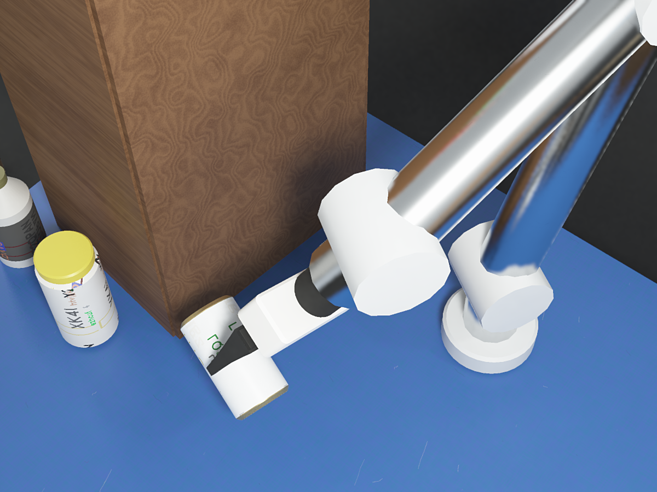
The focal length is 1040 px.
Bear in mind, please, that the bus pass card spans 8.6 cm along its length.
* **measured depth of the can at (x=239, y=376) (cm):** 108.5
